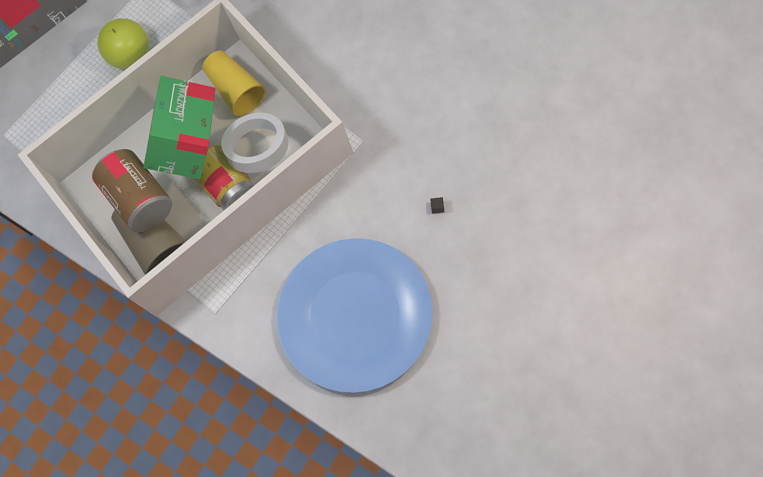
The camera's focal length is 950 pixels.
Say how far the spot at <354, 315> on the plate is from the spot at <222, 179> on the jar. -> The distance is about 0.29m.
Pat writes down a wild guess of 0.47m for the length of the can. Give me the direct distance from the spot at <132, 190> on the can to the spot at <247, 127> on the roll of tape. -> It's about 0.21m.
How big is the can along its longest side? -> Roughly 0.13m.
